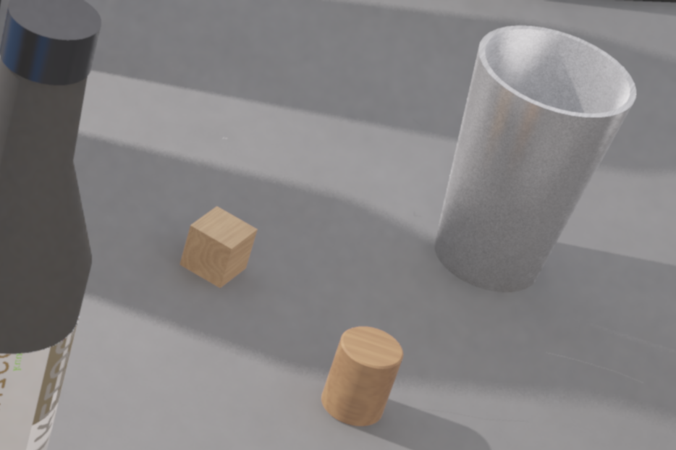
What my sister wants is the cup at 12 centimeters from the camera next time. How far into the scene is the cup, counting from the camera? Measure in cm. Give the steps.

Real size ~ 12.4 cm
Edge pixels: (448, 269), (576, 37)
Size in the image = sqrt((576 - 448)**2 + (269 - 37)**2) = 265 px
Focal length ~ 2200 px
Depth = focal length * real size / size in the image = 2200 * 12.4 / 265 = 102.9 cm
